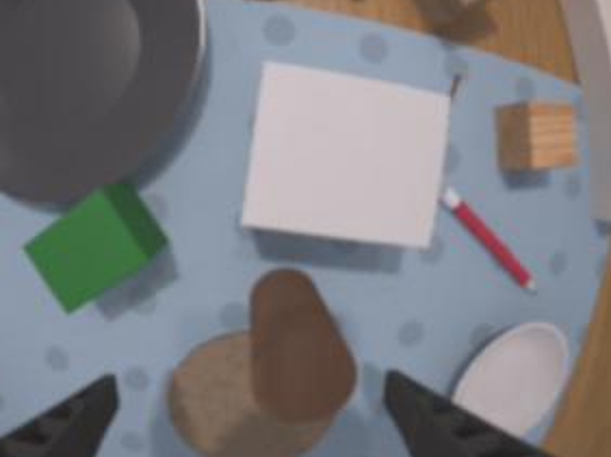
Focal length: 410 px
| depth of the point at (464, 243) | 0.21 metres |
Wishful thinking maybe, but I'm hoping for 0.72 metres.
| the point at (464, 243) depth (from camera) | 0.21 metres |
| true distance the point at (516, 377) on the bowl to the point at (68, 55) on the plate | 0.32 metres |
